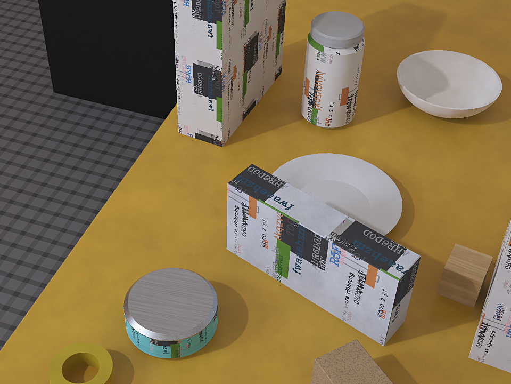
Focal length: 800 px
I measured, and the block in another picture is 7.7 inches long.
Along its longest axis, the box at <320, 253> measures 7.7 inches.
